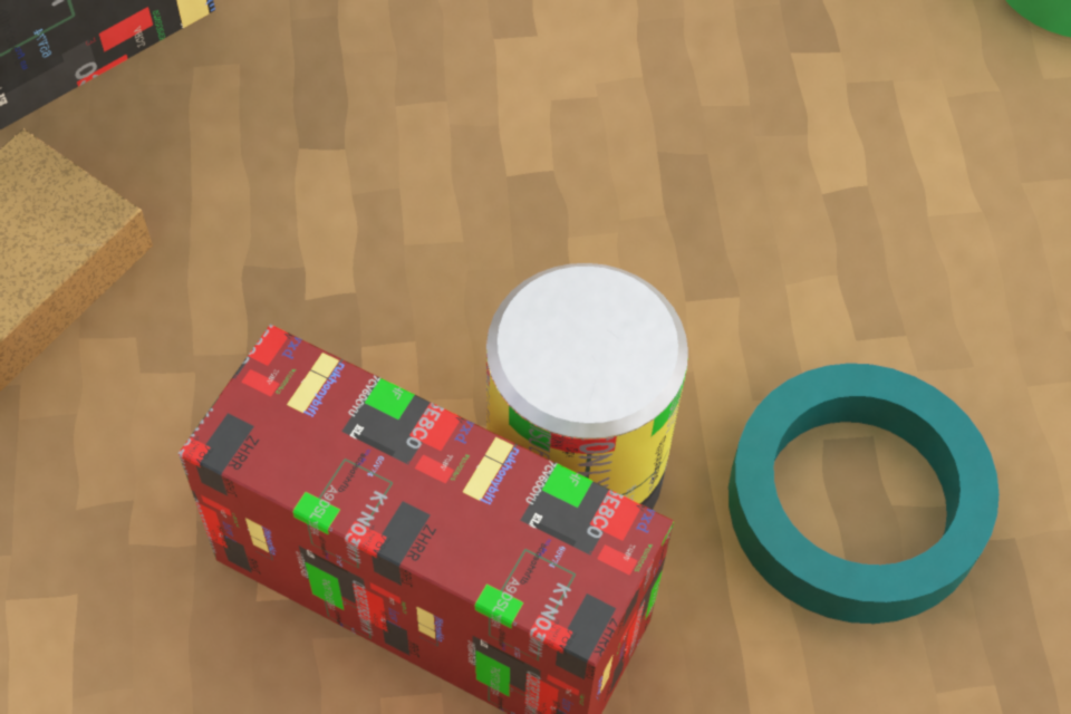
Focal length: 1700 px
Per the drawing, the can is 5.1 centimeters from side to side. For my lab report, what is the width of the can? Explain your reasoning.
Physical span = 5.1 cm (your figure)
There's nothing to calculate: the width is 5.1 cm.
